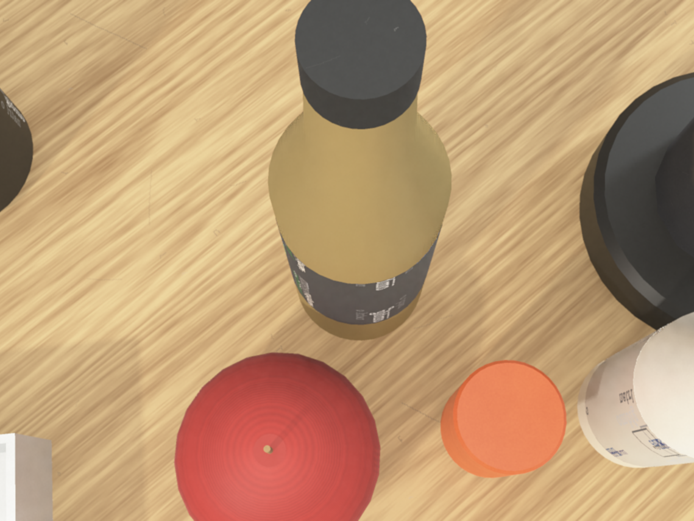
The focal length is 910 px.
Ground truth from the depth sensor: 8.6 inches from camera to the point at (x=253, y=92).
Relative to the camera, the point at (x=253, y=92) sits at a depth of 8.6 inches.
